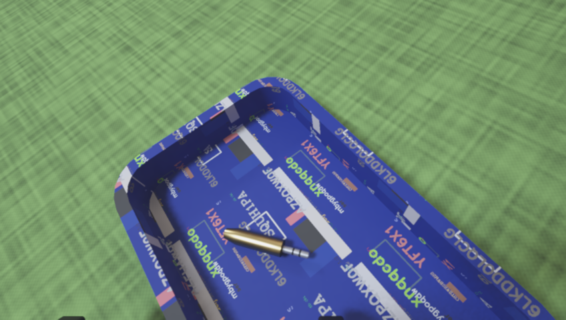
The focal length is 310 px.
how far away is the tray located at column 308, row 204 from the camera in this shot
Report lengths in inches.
6.7
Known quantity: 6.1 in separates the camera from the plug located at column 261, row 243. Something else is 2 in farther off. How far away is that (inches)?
8.1
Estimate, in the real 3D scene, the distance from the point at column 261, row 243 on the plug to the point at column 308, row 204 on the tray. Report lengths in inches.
1.3
